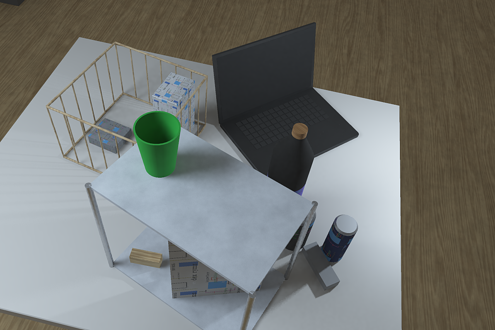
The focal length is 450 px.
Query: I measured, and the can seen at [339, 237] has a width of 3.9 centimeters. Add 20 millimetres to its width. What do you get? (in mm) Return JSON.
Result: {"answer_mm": 59}
